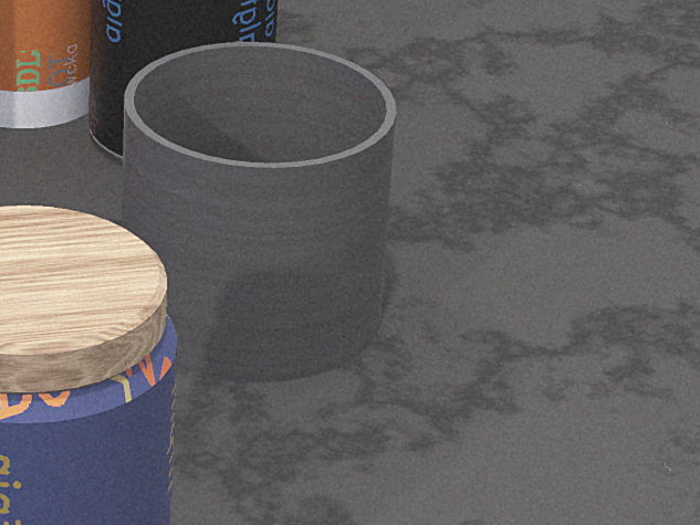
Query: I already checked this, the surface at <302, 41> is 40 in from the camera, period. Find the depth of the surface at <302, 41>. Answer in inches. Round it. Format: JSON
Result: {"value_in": 40}
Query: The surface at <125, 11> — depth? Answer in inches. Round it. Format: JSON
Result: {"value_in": 36}
